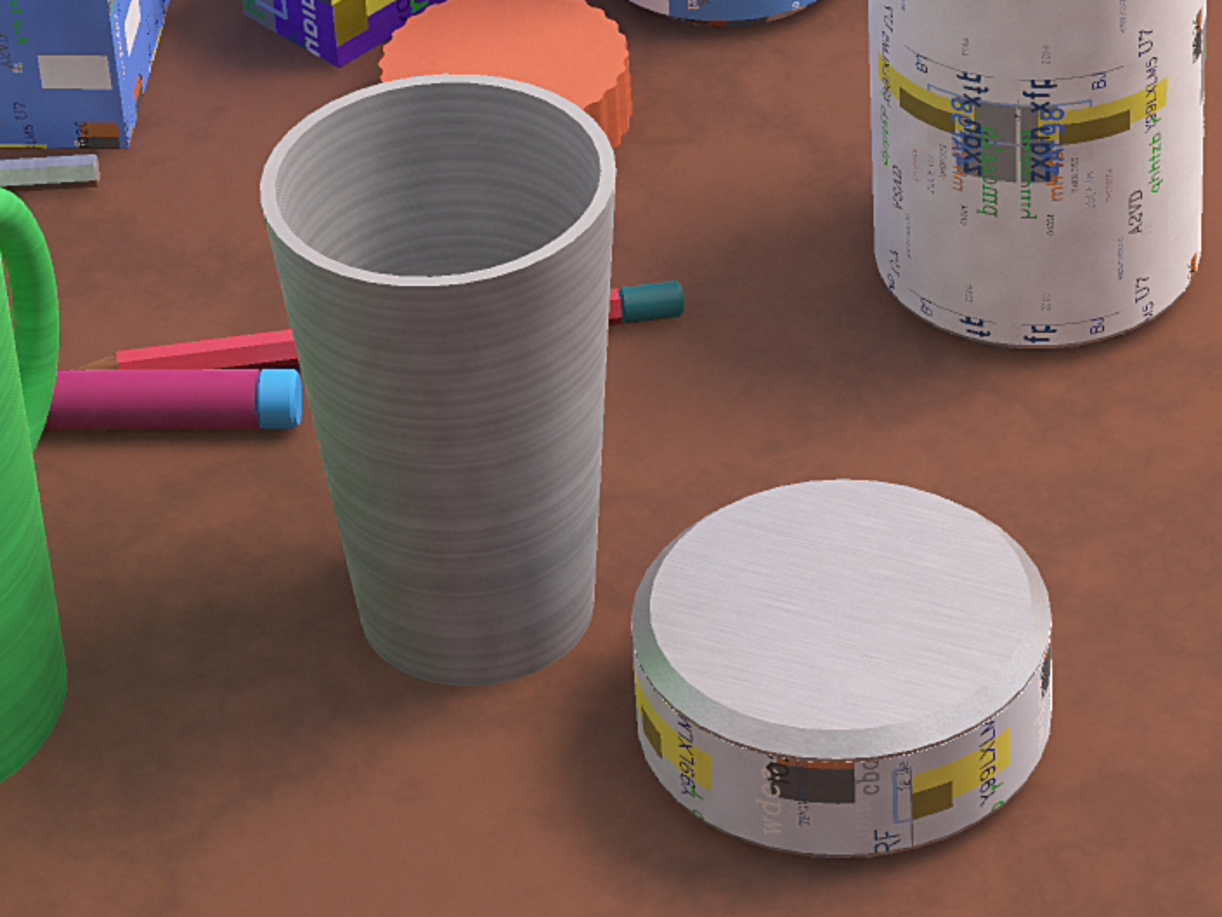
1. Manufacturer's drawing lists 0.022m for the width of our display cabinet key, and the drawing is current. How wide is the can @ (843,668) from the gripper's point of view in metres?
0.083
